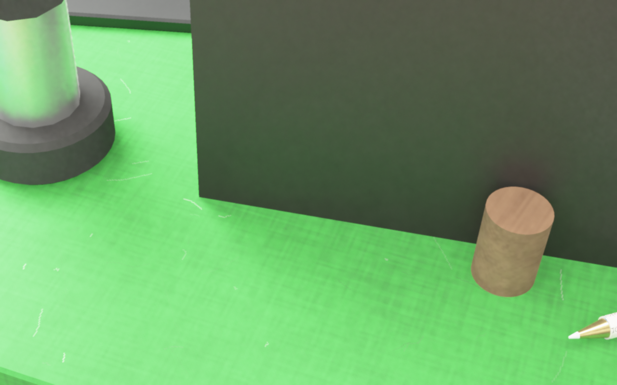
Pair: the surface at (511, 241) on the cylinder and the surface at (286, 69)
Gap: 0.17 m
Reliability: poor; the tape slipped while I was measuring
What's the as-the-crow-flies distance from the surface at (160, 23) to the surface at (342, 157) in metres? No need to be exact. 0.25 m.
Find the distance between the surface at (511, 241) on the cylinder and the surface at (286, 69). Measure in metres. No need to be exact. 0.16 m.
